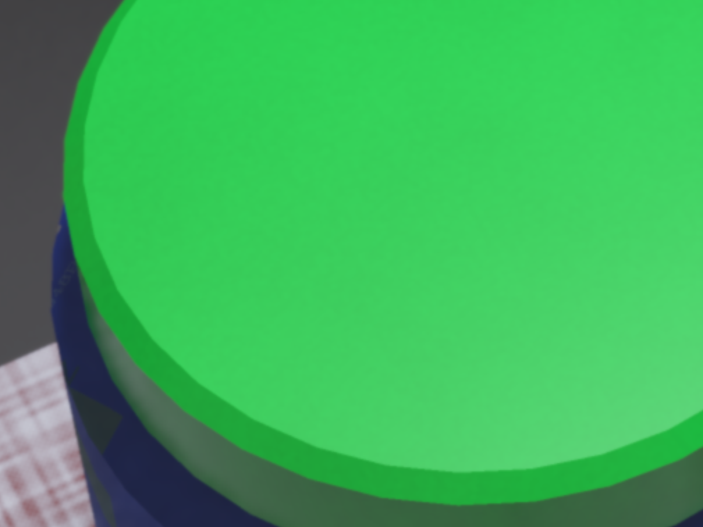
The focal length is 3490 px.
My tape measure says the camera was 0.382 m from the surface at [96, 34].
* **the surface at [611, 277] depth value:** 0.246 m
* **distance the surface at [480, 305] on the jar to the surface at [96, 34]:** 0.144 m
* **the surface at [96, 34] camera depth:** 0.382 m
